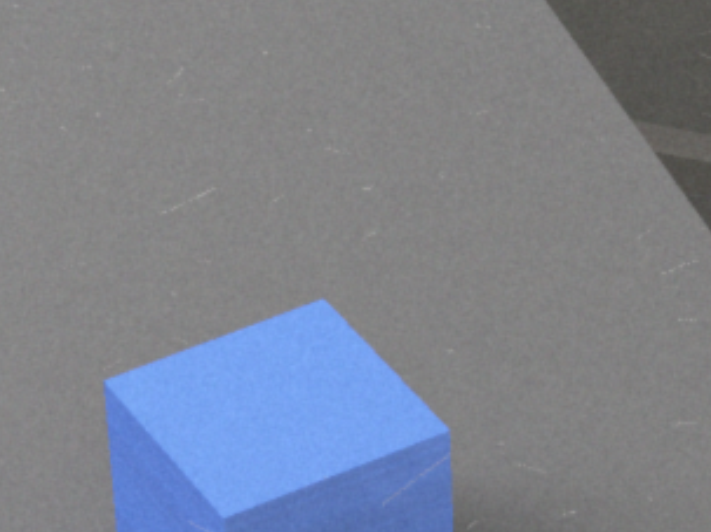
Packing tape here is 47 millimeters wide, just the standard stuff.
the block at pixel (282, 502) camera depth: 519 millimeters
